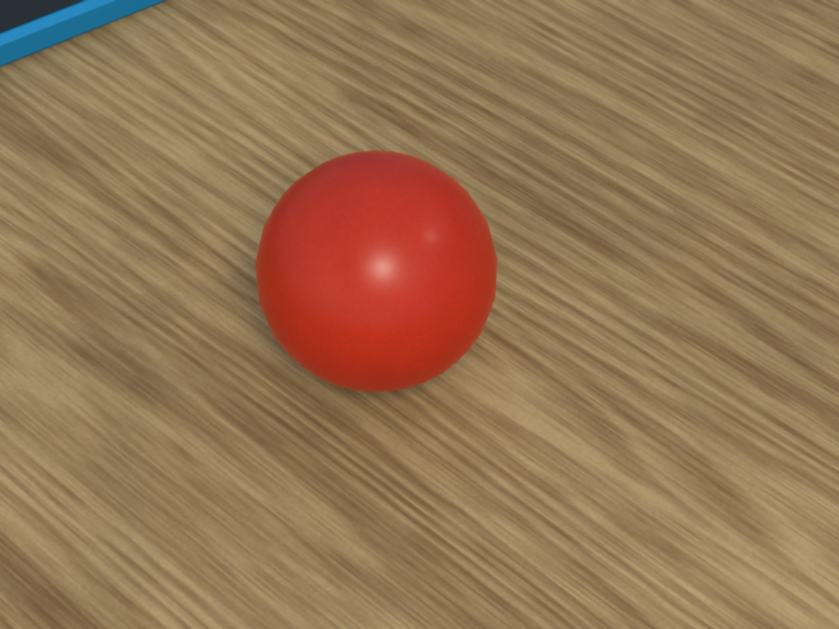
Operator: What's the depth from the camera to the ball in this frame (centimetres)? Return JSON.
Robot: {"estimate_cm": 27.4}
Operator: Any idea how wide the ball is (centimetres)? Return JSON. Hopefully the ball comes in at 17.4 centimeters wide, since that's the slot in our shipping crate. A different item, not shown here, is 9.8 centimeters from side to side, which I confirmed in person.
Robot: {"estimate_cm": 4.1}
